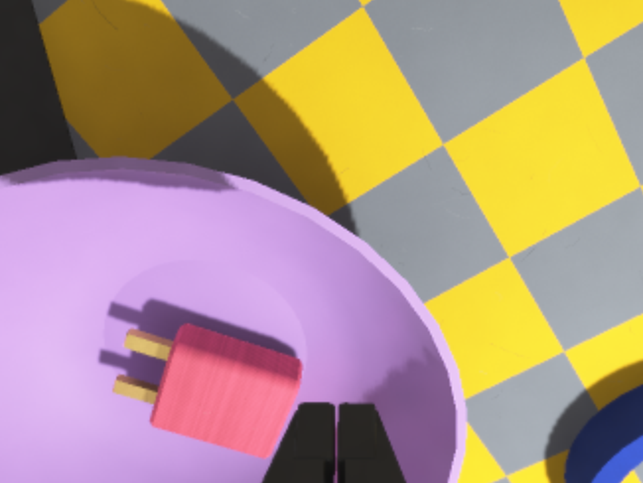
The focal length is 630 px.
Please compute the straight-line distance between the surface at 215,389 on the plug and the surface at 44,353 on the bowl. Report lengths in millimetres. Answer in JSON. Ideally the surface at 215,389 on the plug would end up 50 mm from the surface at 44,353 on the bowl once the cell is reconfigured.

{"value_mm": 67}

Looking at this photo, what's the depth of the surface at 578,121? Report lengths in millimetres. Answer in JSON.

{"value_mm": 204}

